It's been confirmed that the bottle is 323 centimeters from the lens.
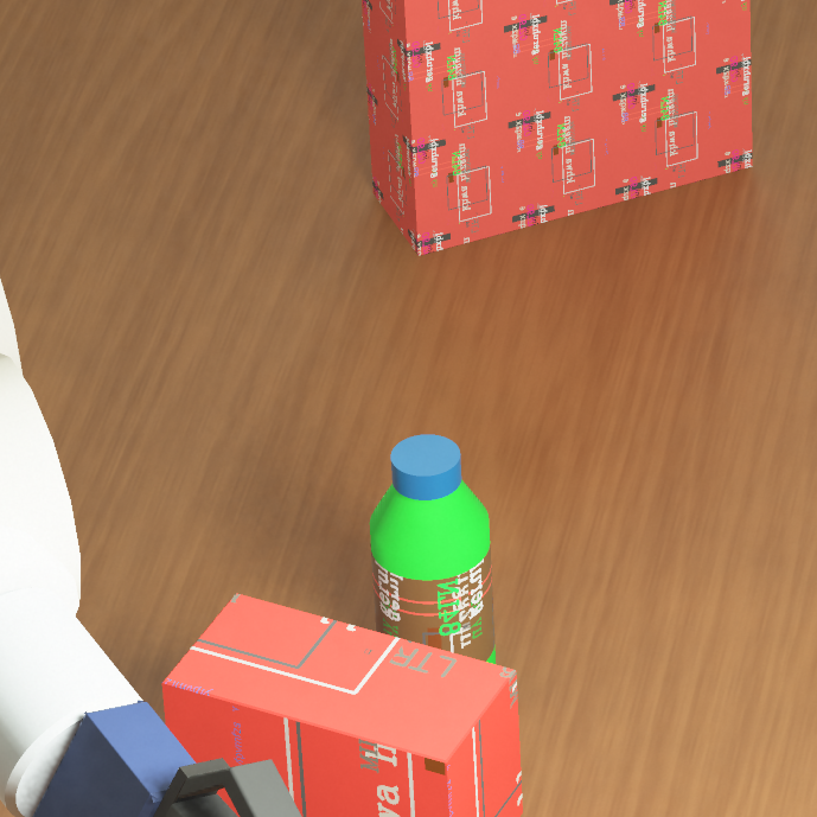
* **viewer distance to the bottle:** 323 centimeters
